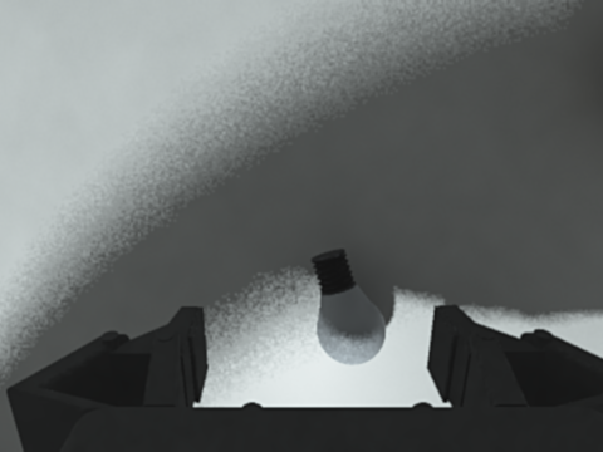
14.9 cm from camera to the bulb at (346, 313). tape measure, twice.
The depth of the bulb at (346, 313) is 14.9 cm.
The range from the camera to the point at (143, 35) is 17.4 cm.
